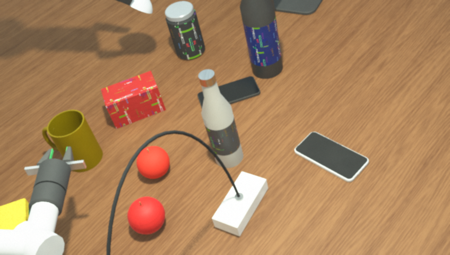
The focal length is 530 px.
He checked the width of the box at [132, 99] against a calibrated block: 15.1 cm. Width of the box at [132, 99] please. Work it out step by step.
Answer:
Physical size = 15.1 cm (your figure)
There's nothing to calculate: the width is 15.1 cm.
